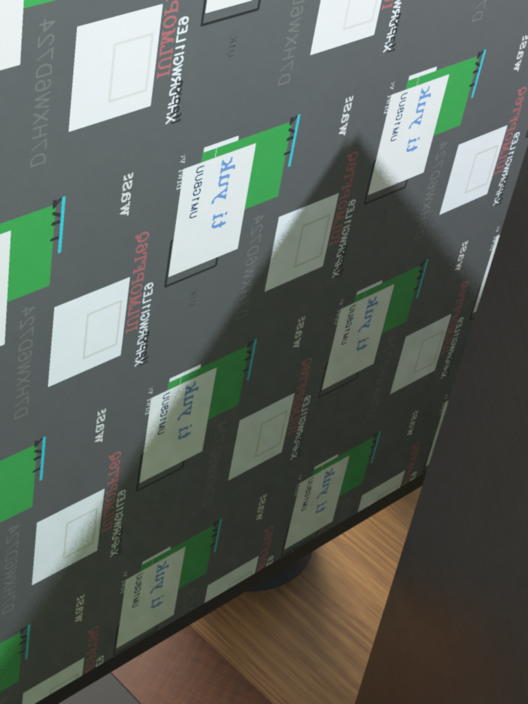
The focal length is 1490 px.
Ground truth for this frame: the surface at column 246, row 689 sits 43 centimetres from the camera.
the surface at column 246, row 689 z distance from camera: 43 centimetres
